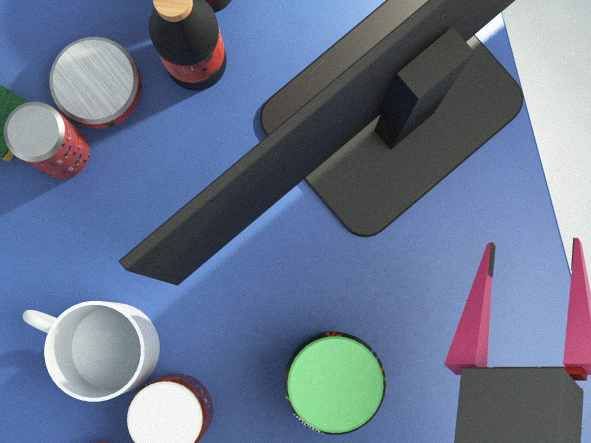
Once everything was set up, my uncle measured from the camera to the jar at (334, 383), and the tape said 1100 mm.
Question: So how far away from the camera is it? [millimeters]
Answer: 1100 mm.

